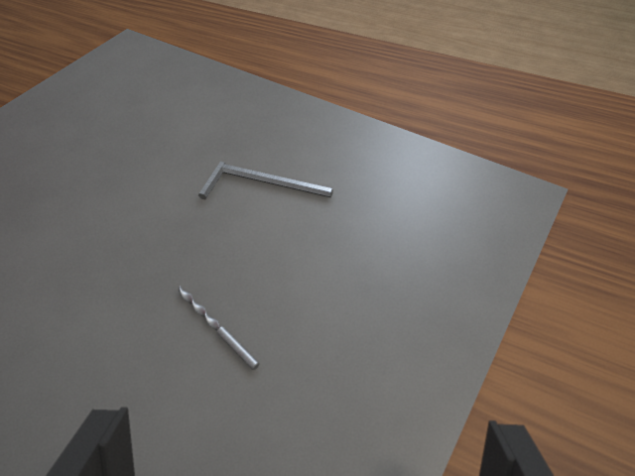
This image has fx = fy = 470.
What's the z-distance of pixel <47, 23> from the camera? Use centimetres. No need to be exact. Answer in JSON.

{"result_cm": 39}

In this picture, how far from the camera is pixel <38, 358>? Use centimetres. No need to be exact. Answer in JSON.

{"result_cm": 21}

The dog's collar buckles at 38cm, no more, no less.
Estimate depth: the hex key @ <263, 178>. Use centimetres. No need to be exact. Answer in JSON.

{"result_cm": 27}

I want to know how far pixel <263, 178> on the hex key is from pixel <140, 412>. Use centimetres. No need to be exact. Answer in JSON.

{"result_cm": 13}

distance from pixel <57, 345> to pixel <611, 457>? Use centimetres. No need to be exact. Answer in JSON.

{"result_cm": 23}

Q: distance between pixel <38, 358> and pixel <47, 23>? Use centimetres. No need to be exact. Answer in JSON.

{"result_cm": 31}

